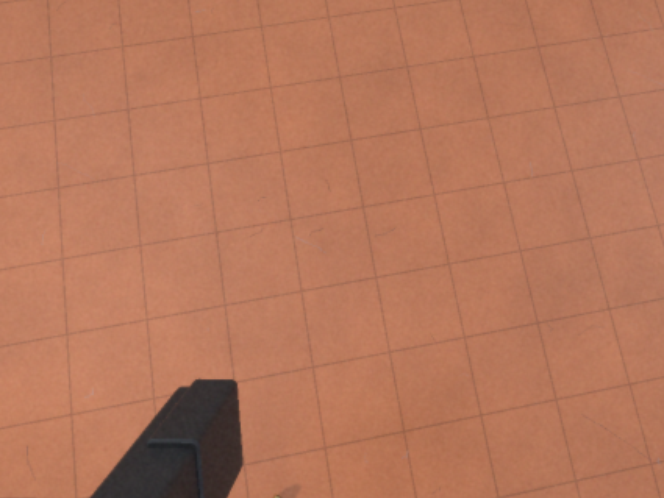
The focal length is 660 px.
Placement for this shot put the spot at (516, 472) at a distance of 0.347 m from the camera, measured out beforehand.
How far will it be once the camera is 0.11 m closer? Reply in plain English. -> That comes to 0.237 m.
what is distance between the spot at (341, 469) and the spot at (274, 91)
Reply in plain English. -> Straight line: 0.221 m.
